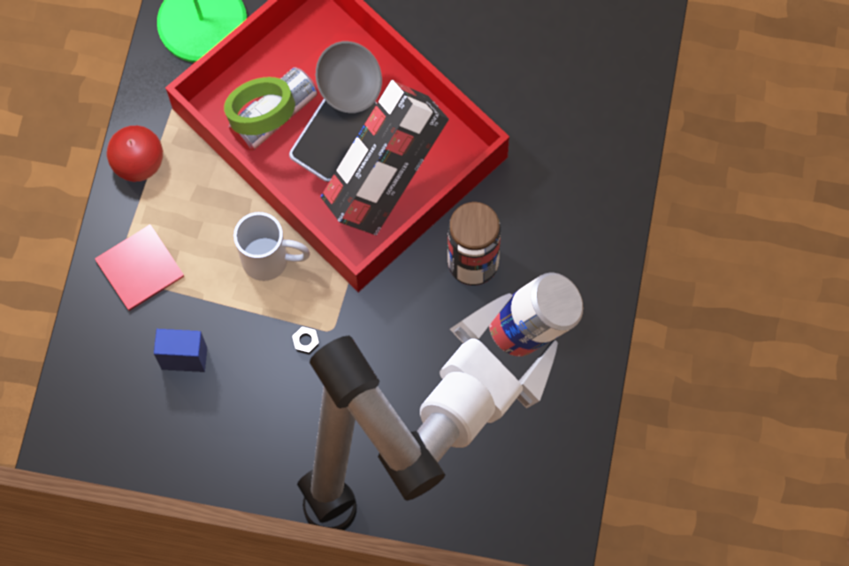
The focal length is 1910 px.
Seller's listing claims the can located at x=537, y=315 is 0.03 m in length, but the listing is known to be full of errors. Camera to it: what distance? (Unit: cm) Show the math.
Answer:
Real size ≈ 12.5 cm
Edge pixels: (495, 342), (576, 288)
Size in the image = √((576 − 495)² + (342 − 288)²) = 97 px
Depth = focal length × real size / size in the image = 1910 × 12.5 / 97 = 246.1 cm
